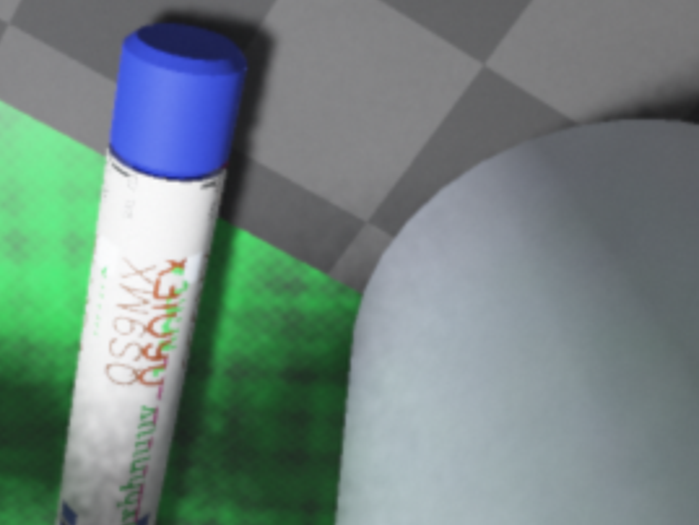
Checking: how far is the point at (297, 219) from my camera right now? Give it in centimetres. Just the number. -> 9.3
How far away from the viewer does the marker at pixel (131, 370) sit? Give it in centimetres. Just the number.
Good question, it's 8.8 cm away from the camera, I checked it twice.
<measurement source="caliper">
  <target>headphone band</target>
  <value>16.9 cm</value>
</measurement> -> 8.8
